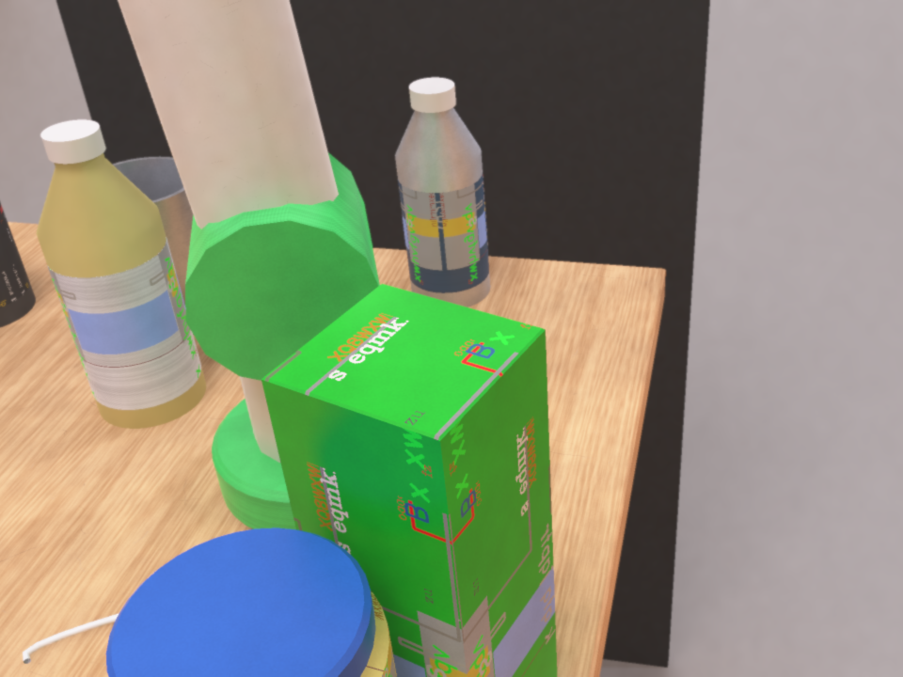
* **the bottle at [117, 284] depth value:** 0.577 m
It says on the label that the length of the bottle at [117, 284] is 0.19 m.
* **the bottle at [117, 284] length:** 0.19 m
